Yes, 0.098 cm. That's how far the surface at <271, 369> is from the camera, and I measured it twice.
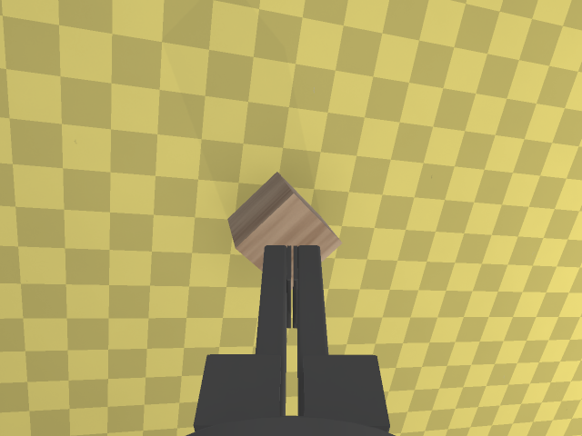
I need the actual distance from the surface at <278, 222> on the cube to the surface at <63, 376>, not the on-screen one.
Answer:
0.171 metres
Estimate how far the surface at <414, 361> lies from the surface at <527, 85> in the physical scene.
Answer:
0.208 metres
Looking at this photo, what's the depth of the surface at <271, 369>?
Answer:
About 0.098 metres, going by the photo. Is 0.098 cm a typo?
